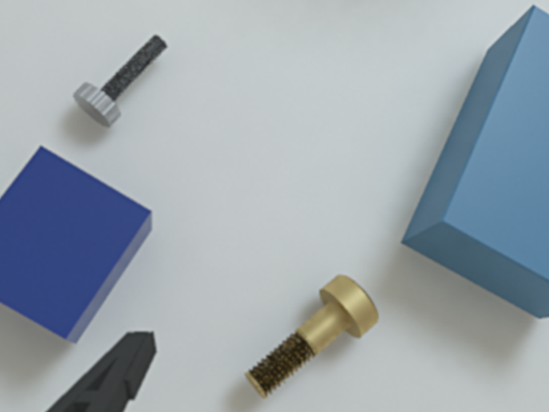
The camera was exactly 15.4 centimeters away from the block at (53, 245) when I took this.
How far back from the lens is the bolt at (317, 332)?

16.8 centimeters

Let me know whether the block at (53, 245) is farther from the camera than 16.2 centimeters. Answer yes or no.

No

